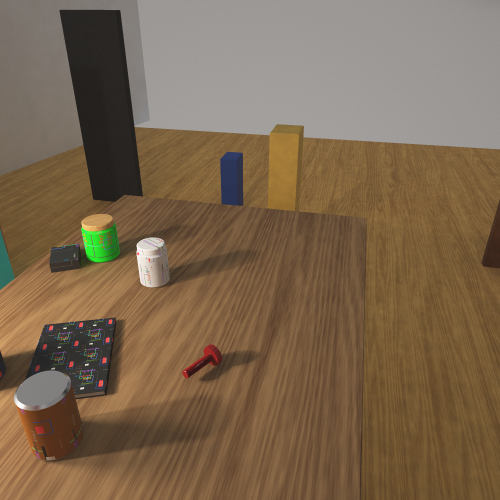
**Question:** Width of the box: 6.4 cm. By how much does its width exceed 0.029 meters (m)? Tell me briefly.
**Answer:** It works out to 0.035 meters.

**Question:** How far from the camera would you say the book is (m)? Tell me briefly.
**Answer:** Depth: 0.719 meters.

